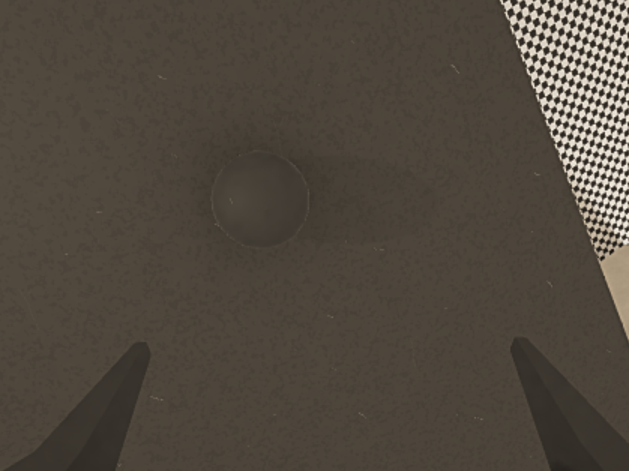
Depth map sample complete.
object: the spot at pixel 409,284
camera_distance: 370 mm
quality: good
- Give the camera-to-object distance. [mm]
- In camera coordinates, the spot at pixel 409,284 has a depth of 370 mm.
